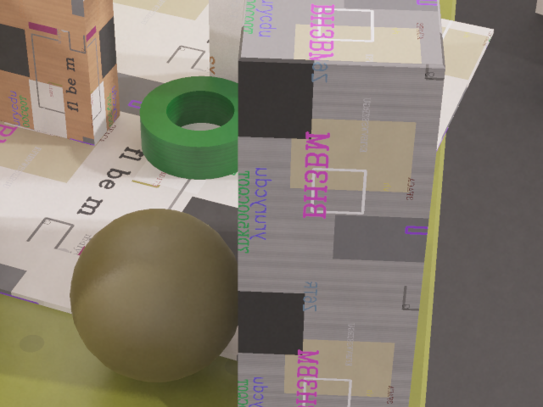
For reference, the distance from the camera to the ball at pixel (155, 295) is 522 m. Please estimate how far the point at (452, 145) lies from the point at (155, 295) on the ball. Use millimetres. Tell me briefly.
~1444 mm
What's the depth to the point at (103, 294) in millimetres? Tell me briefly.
527 mm.
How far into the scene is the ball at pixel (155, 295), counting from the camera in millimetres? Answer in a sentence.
It looks closer to 522 mm, so I'd double-check that 522 m.
